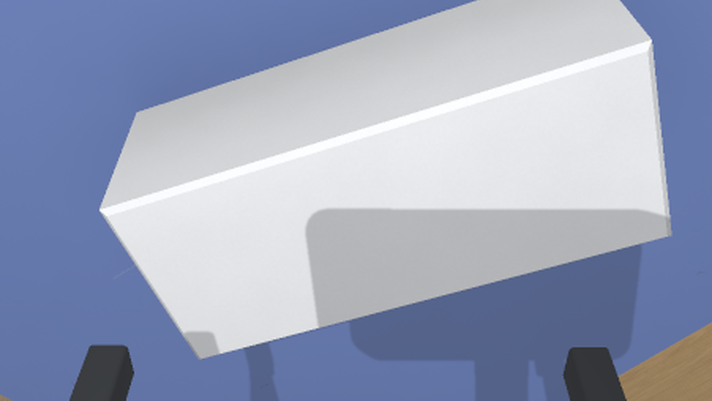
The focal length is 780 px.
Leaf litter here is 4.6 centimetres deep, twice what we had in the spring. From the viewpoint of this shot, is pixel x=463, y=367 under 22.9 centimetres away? no
